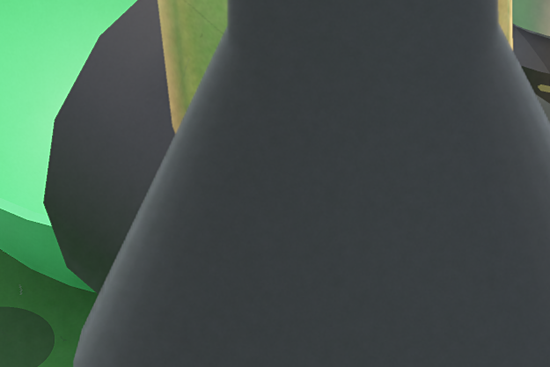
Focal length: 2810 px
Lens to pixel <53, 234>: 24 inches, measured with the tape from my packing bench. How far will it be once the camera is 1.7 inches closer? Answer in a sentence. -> That would be 22.3 inches.
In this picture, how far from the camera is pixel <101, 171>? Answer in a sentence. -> The camera is 18.7 inches from pixel <101, 171>.
